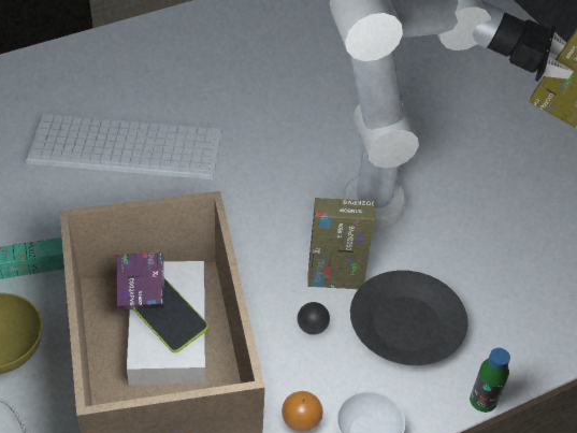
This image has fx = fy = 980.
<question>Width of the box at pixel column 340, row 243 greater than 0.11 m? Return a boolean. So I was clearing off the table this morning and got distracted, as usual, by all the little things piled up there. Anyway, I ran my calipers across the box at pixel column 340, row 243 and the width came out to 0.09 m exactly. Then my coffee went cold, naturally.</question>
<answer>False</answer>
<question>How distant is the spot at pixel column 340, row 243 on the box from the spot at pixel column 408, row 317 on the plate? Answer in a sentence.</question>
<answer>I get 0.17 m.</answer>
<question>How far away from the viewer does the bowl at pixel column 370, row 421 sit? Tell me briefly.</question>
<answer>Depth: 1.41 m.</answer>
